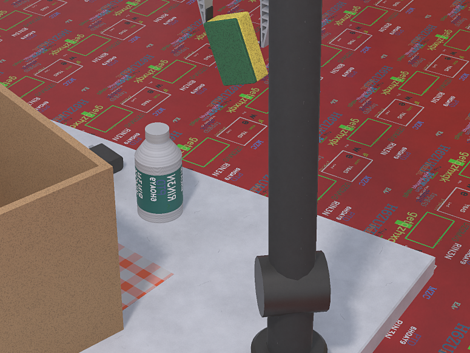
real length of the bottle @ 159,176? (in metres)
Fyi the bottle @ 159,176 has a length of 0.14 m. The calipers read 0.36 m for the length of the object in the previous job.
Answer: 0.14 m
